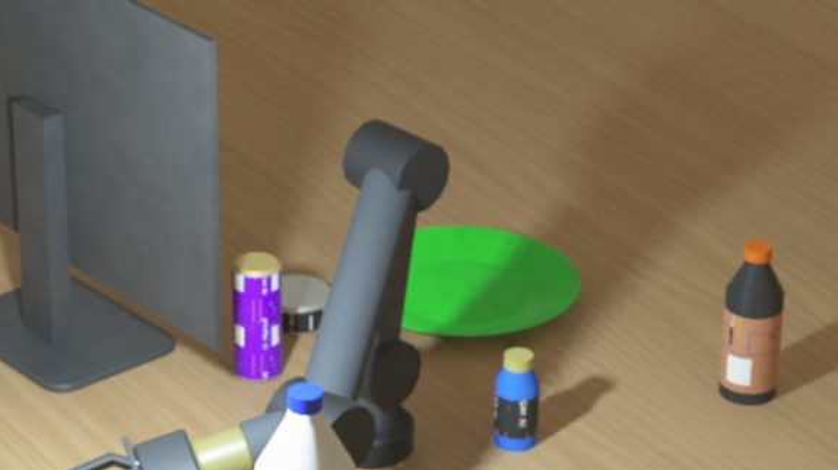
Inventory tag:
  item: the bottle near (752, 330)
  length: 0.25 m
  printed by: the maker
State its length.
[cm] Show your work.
Real size = 25.0 cm (as stated)
So the length is 25.0 cm.
